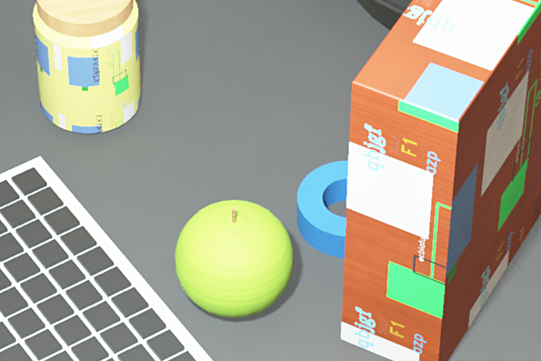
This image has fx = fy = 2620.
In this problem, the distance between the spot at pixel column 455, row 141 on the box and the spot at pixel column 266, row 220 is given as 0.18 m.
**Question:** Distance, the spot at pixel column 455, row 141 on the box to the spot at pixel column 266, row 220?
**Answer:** 0.18 m

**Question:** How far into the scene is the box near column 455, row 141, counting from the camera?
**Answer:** 1.37 m

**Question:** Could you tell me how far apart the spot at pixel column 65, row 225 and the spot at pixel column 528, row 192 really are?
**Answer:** 0.28 m

